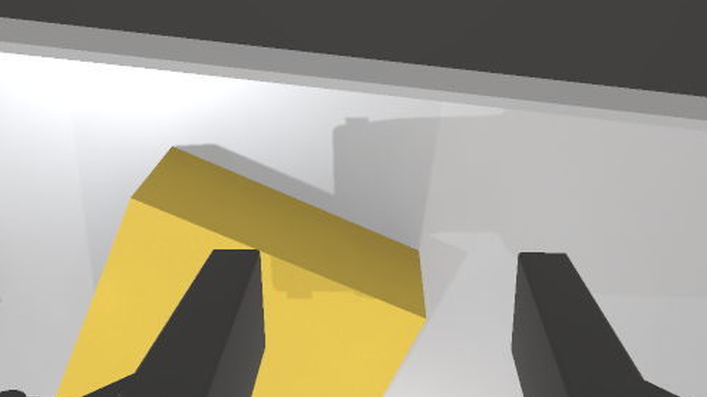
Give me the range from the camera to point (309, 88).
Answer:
That's 6.8in.
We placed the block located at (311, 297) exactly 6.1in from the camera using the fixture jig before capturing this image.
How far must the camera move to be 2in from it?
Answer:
Going by the figure you gave, it's 4.1in.
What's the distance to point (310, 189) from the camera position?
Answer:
The camera is 7.1in from point (310, 189).
